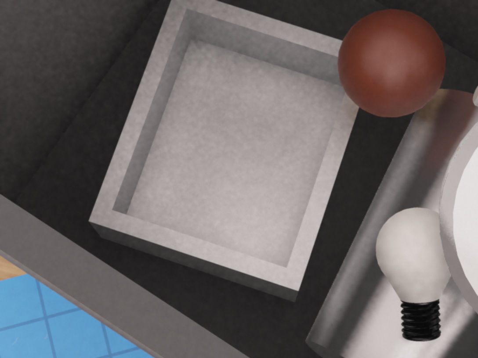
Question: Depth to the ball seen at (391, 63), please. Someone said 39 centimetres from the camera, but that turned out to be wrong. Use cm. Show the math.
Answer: Real size ~ 3.9 cm
Endpoints: (343, 87), (440, 39)
Size in pixels = sqrt((440 - 343)**2 + (87 - 39)**2) = 108 px
Focal length ~ 1130 px
Distance = focal length * real size / size in pixels = 1130 * 3.9 / 108 = 40.8 cm
